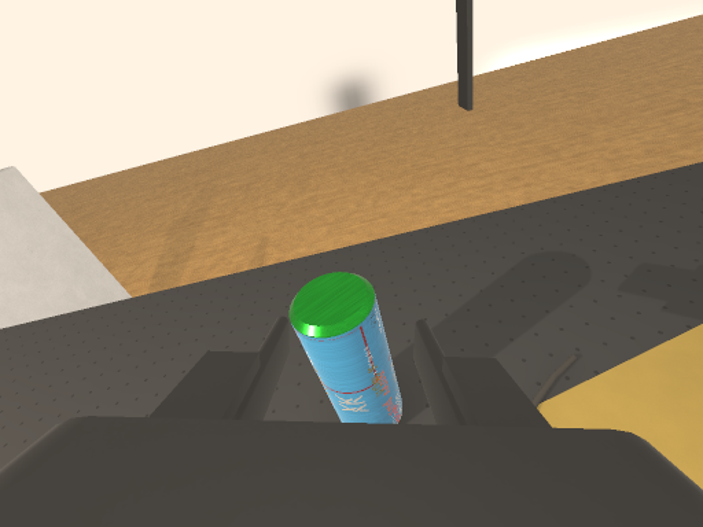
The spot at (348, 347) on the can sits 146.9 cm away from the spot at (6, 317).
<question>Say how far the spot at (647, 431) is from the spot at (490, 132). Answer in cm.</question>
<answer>326.7 cm</answer>
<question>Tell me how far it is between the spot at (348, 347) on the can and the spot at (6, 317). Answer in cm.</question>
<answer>146.9 cm, as you mentioned.</answer>
